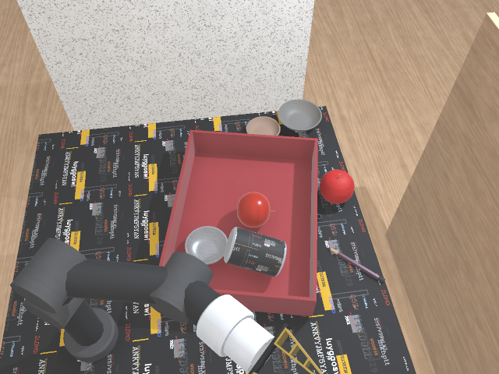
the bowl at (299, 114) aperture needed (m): 0.11
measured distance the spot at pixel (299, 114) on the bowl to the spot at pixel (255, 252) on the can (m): 0.48
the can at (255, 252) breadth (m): 0.07
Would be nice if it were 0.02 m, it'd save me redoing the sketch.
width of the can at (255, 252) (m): 0.07
